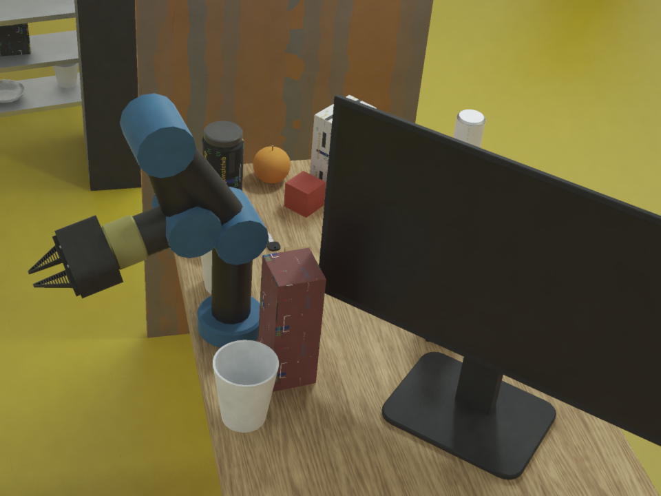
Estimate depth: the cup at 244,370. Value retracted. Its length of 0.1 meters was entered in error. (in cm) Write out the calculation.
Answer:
Real size ~ 12.8 cm
Endpoints: (245, 340), (245, 432)
Size in pixels = 432 - 340 = 92 px
Focal length ~ 1100 px
Distance = focal length * real size / size in pixels = 1100 * 12.8 / 92 = 153.0 cm
